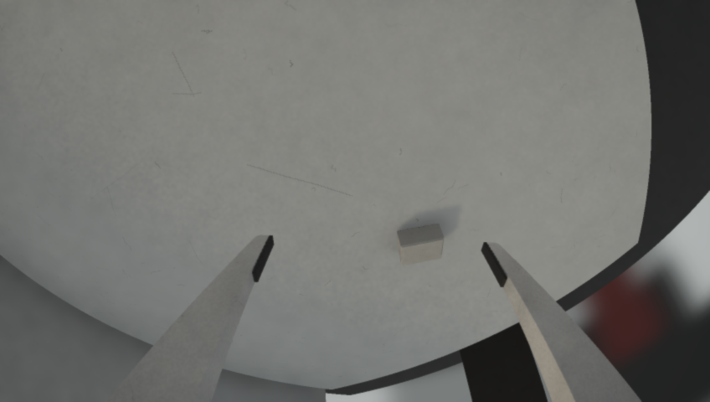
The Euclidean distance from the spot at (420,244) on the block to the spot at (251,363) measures 394 millimeters.
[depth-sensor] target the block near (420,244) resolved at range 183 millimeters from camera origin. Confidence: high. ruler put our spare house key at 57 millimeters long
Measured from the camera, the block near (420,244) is 183 millimeters away.
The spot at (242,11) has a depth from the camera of 94 millimeters.
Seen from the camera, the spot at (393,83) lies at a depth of 124 millimeters.
